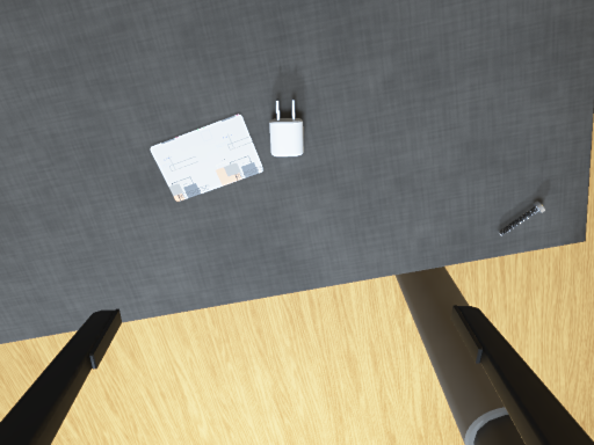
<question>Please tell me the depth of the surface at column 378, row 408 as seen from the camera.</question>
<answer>about 1.421 meters</answer>
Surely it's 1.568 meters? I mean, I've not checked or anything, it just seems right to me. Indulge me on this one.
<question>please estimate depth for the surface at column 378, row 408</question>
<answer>about 1.421 meters</answer>
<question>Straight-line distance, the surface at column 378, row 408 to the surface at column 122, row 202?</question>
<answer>about 1.259 meters</answer>
